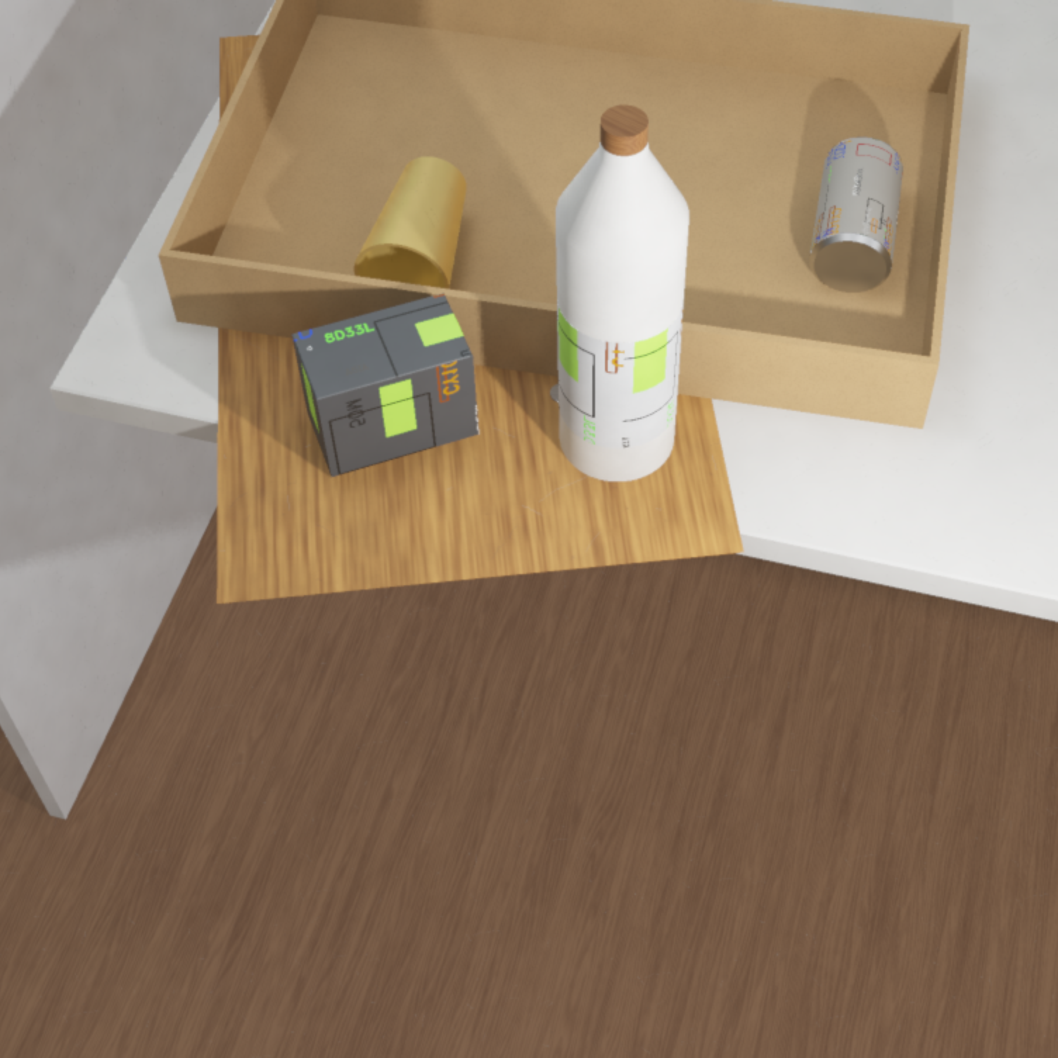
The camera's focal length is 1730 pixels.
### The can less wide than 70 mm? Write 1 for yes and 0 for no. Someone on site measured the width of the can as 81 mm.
0

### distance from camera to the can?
about 1741 mm

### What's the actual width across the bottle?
about 107 mm

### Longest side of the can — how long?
about 166 mm

